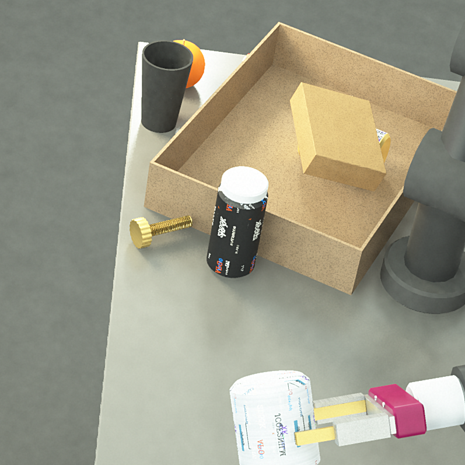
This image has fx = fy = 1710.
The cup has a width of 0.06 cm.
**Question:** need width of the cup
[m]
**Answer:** 0.06 cm can't be right. It looks like about 0.06 meters.

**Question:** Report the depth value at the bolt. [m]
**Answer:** 2.16 meters

